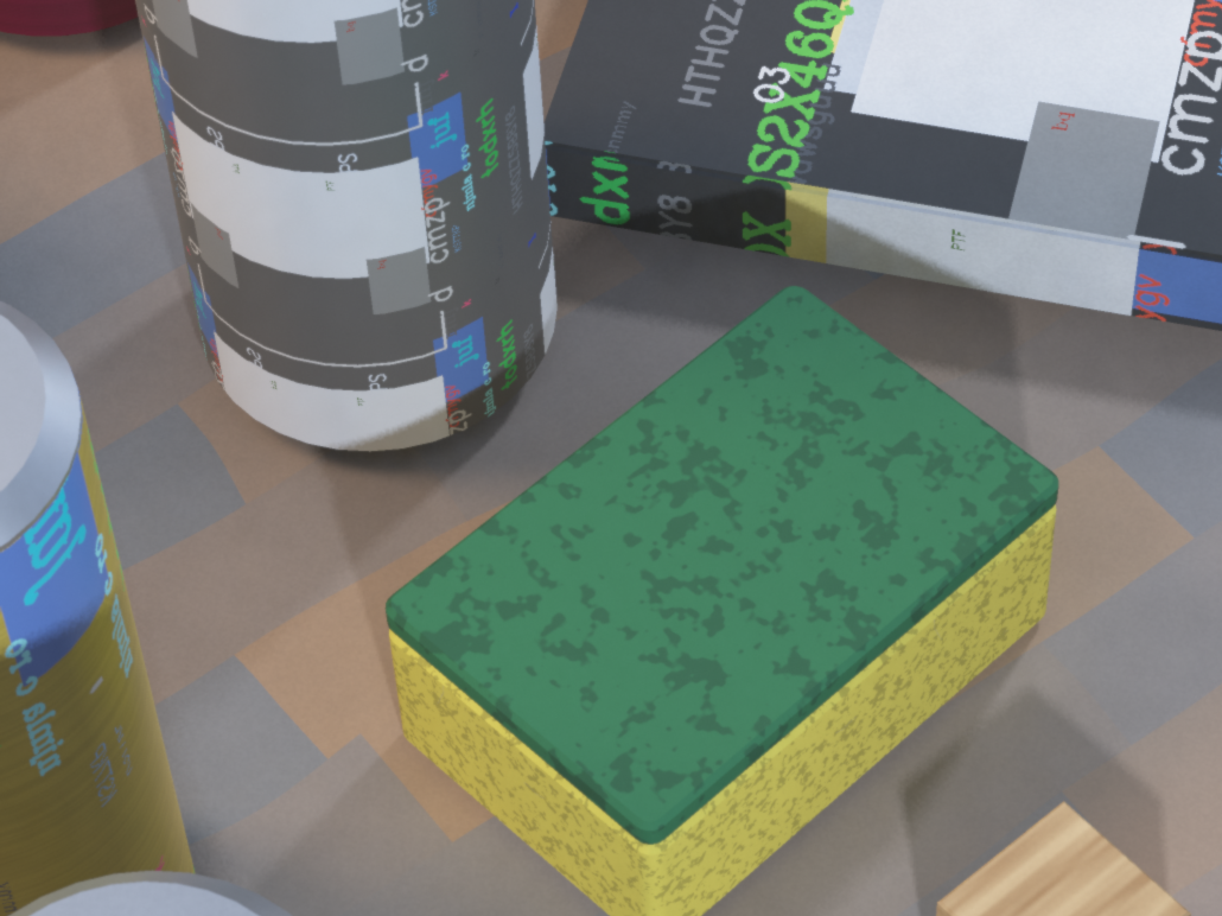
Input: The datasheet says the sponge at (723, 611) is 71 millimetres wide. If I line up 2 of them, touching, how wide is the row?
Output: 142 millimetres
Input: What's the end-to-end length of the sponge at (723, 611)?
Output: approx. 102 millimetres
